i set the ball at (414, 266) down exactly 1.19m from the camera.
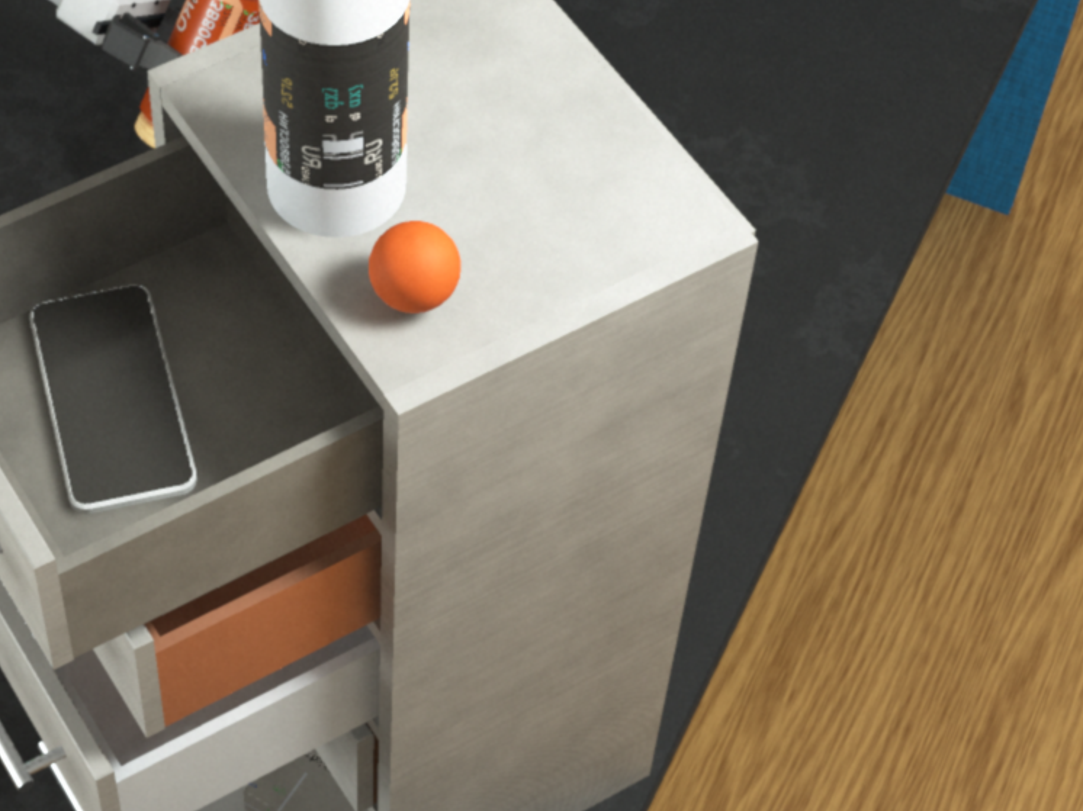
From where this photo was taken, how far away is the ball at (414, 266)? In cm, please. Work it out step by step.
Depth = 119.0 cm (as stated)
So the depth is 119.0 cm.
